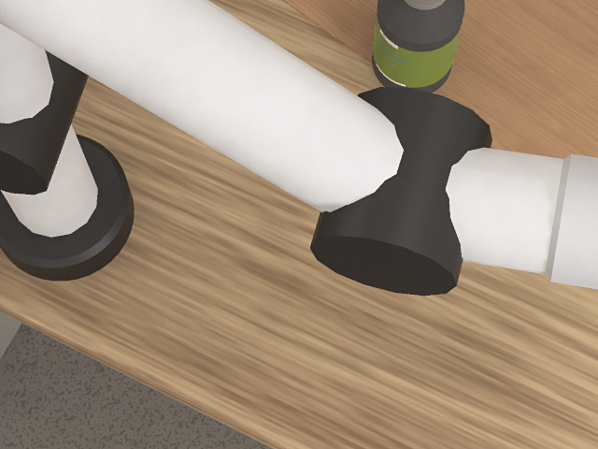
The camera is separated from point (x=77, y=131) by 86.5 cm.
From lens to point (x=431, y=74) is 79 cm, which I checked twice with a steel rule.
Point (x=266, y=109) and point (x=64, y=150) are 19 cm apart.
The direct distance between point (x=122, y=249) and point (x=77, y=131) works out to 8.3 cm.
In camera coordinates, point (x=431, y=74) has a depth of 79 cm.
